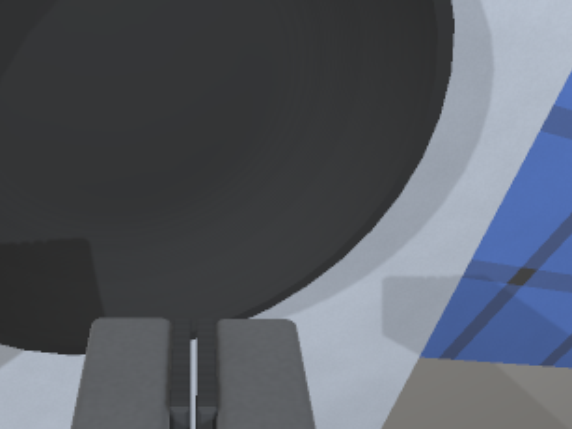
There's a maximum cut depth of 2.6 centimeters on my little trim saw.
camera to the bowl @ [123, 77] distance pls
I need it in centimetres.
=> 13.8
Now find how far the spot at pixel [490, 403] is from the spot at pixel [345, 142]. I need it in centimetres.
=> 228.7
